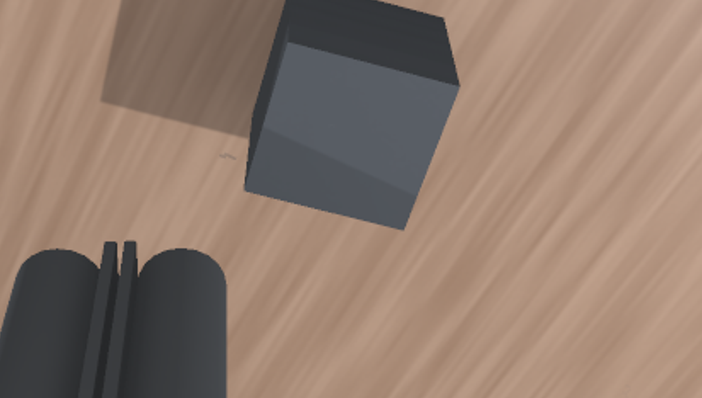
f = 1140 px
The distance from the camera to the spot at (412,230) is 0.158 metres.
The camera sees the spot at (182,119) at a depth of 0.149 metres.
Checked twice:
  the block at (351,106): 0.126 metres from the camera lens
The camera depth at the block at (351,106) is 0.126 metres.
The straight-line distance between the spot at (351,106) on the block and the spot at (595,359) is 0.066 metres.
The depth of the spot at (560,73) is 0.146 metres.
